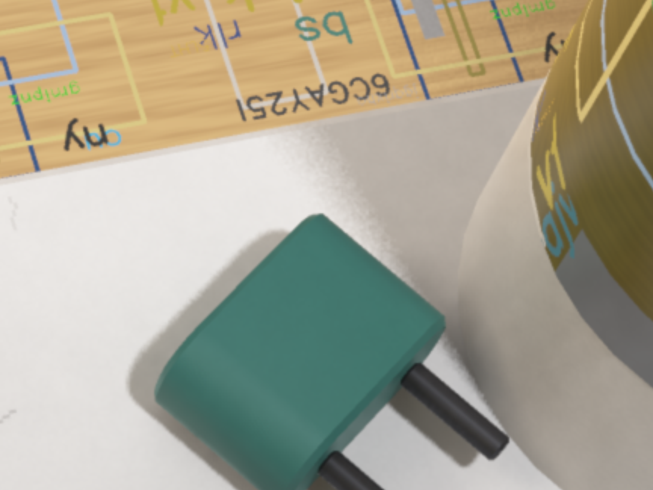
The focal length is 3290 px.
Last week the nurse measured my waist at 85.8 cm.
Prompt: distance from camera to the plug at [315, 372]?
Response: Estimated at 45.5 cm.

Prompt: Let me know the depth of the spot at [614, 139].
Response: About 41.9 cm.

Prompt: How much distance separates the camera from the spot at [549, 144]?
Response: 44.3 cm or so.

